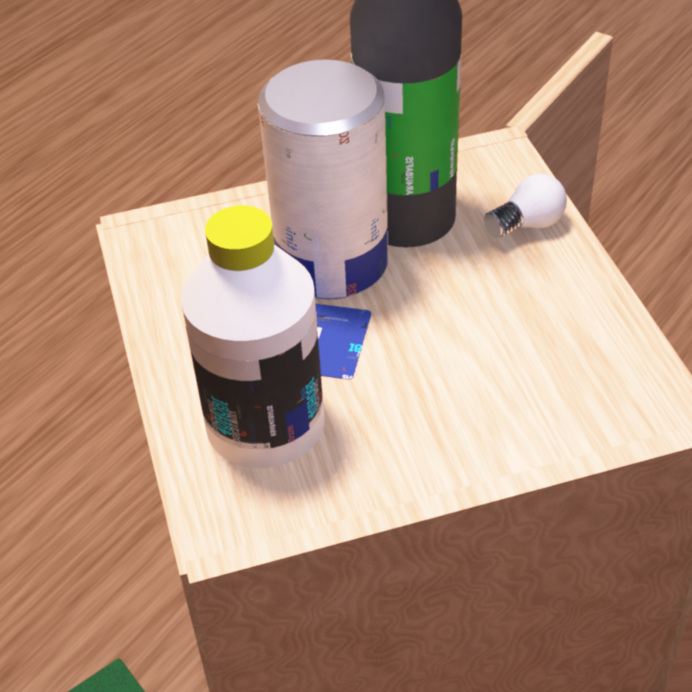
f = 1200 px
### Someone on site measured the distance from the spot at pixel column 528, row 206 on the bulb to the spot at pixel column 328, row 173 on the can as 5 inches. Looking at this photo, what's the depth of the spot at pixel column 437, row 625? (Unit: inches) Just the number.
23

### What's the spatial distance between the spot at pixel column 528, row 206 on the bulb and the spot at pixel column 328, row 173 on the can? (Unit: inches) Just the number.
5

